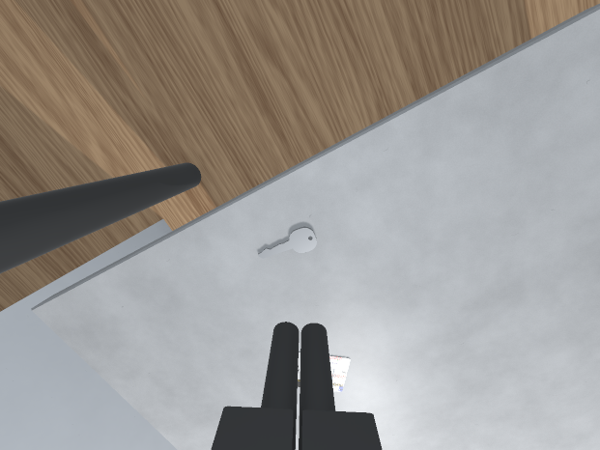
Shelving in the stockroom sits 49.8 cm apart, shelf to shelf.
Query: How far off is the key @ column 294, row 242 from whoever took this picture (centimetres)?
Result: Around 22.4 cm
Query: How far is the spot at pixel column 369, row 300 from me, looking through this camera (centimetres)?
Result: Around 24.7 cm
